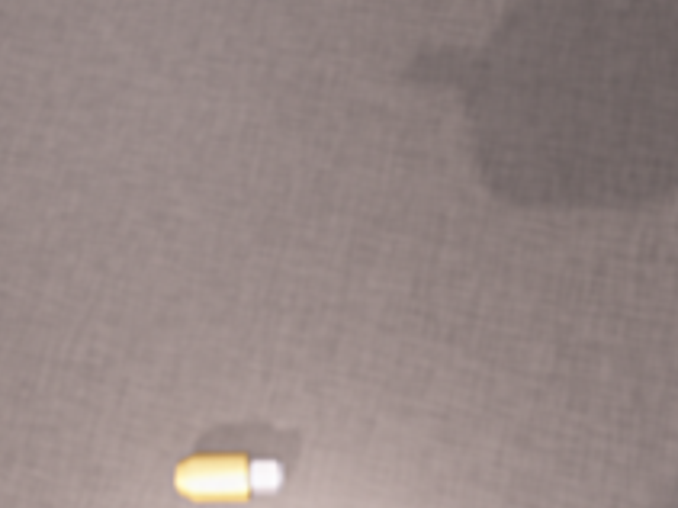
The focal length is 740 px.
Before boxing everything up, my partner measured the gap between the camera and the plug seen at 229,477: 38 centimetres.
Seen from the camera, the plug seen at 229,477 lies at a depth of 38 centimetres.
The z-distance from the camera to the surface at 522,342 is 44.2 centimetres.
